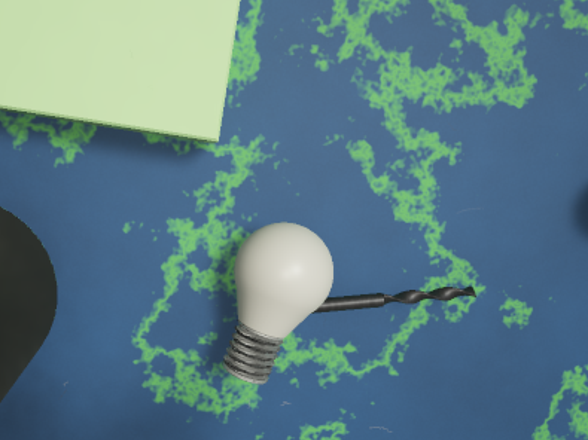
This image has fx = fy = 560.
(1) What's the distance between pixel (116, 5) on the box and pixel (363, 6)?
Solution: About 84 mm
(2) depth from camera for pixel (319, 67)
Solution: About 196 mm
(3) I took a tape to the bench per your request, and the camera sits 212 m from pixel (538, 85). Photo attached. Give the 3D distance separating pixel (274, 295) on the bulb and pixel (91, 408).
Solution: About 84 mm
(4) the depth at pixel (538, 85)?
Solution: That 212 m doesn't fit this picture. I'd estimate 212 mm.
